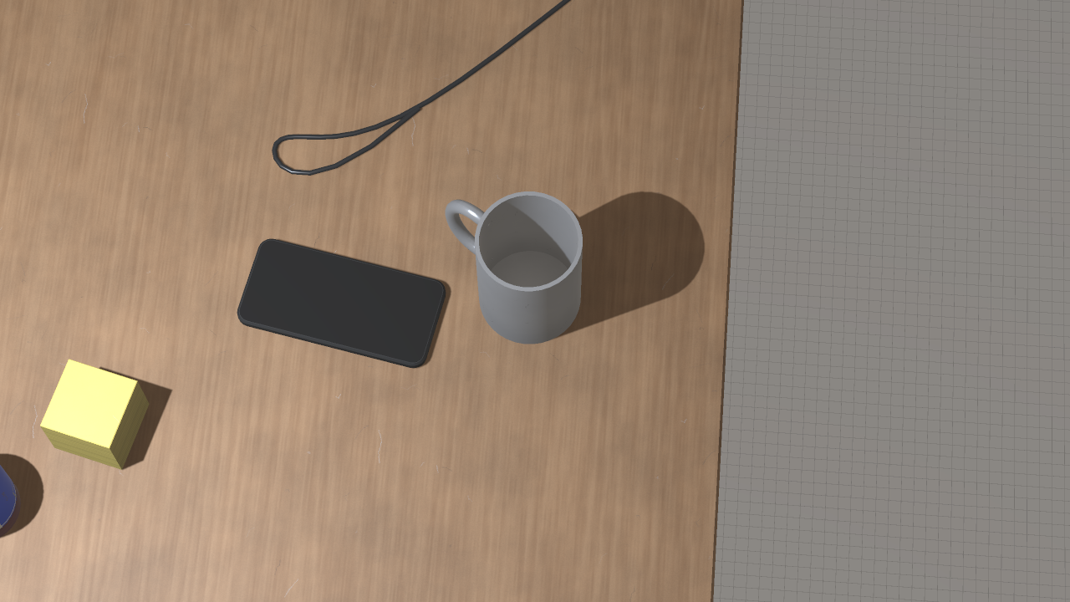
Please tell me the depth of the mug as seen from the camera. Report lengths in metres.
Approx. 1.72 meters.
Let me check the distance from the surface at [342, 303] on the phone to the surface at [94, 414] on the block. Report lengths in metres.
Approx. 0.2 meters.
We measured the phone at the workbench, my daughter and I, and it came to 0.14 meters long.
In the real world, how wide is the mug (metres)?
Approx. 0.08 meters.
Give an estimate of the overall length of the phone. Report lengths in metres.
0.14 meters.
